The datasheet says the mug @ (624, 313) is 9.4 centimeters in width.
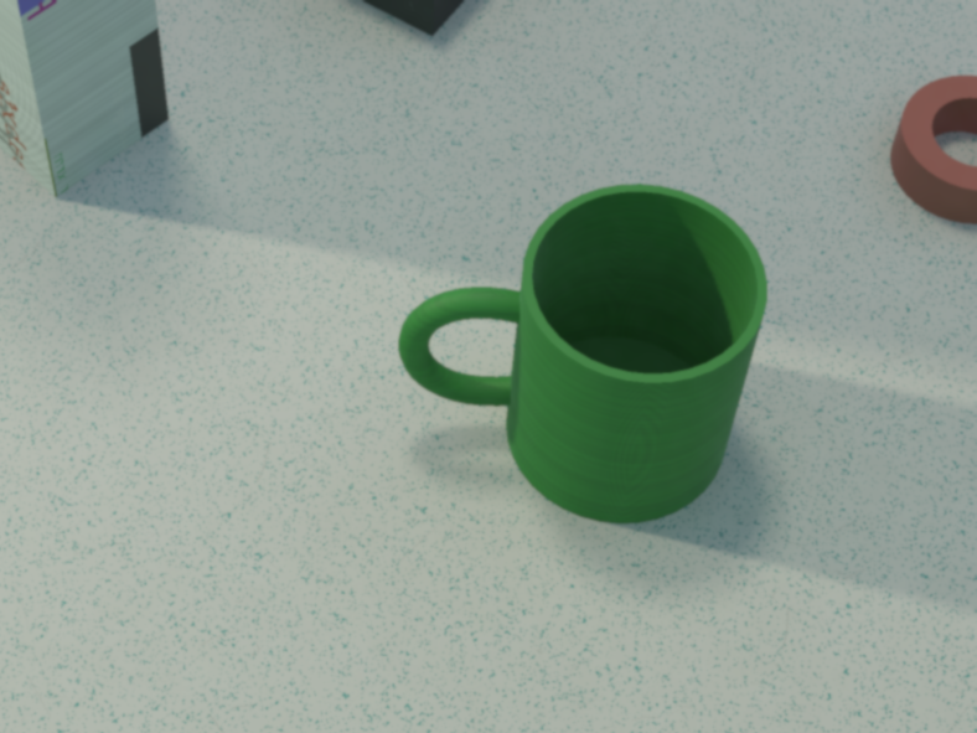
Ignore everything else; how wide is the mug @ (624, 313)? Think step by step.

Real span = 9.4 cm, as given
So the width is 9.4 cm.
